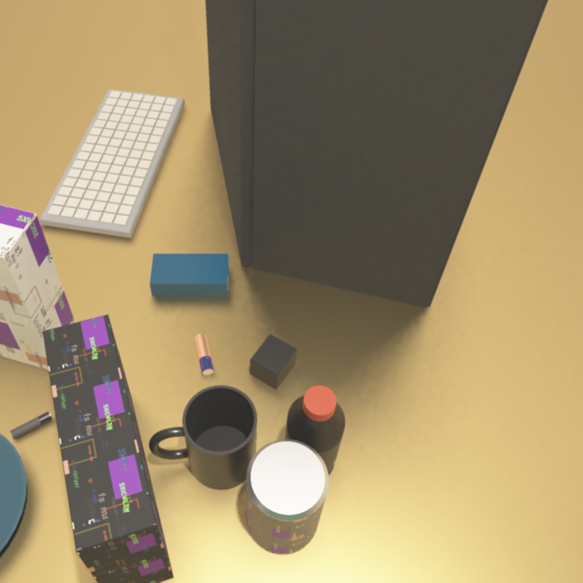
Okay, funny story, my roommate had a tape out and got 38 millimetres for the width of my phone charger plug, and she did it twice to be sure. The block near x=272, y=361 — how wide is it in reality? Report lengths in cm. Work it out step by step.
Distance ≈ 75.0 cm
Endpoints: (256, 351), (289, 371)
Size in pixels = √((289 − 256)² + (371 − 351)²) = 39 px
Focal length ≈ 650 px
Actual size = distance × size in pixels ÷ focal length = 75.0 × 39 ÷ 650 = 4.5 cm
